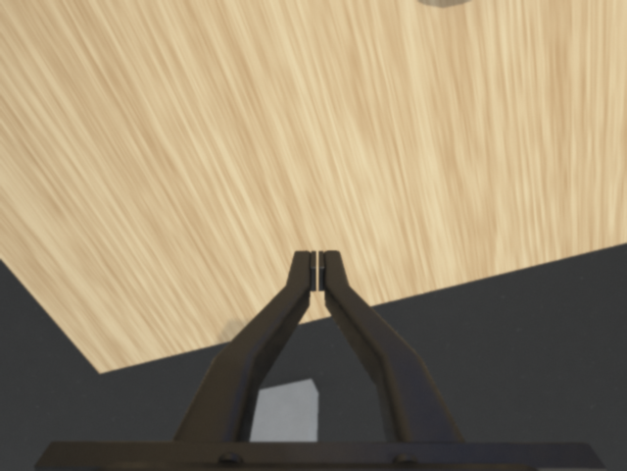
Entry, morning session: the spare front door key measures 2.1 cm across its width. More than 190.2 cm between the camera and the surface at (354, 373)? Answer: No.
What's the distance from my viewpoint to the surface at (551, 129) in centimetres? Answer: 21.8 cm.
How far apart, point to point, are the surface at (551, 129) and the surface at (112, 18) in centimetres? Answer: 27.1 cm.
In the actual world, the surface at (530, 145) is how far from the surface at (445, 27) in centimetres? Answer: 9.2 cm.
